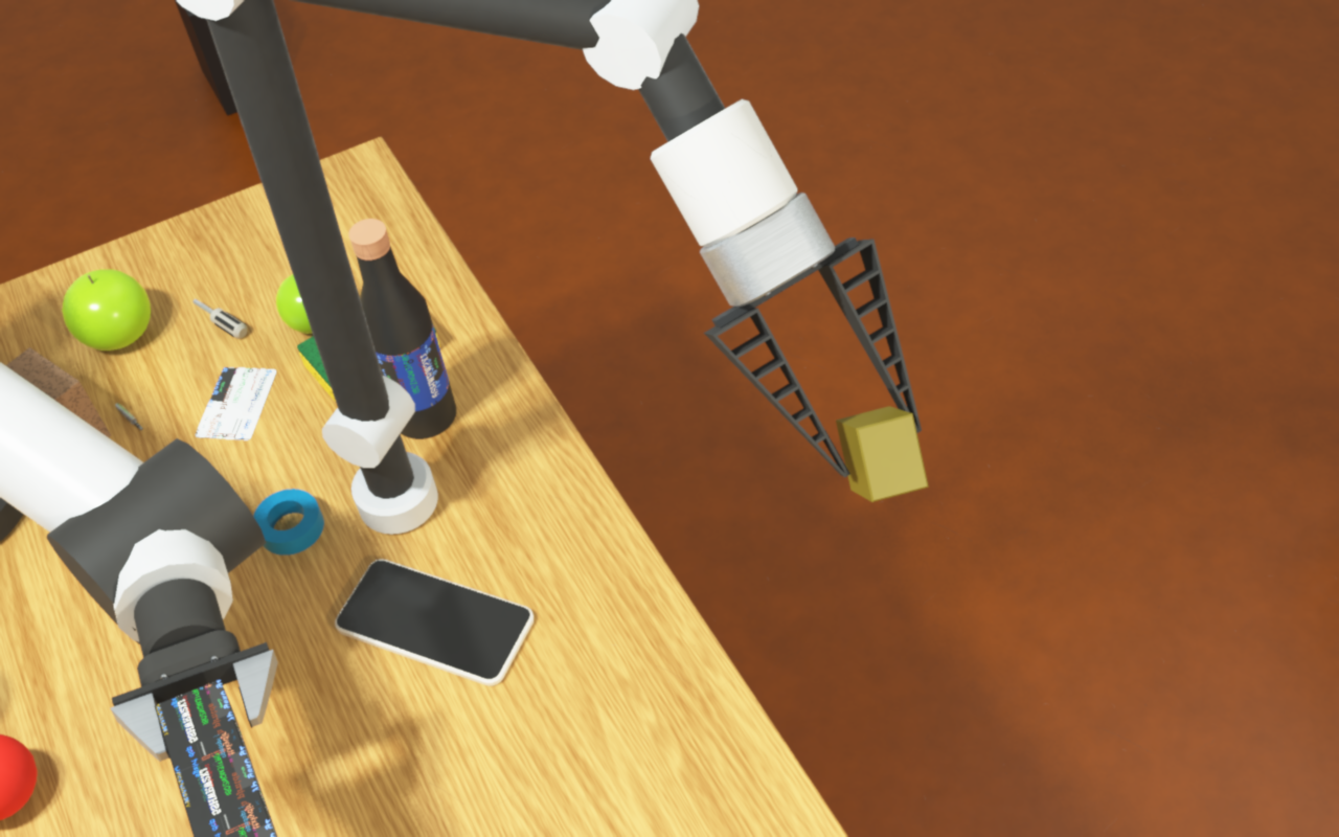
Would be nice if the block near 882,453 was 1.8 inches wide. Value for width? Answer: 2 inches
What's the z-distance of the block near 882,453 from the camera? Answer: 35.7 inches
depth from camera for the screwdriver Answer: 55.5 inches
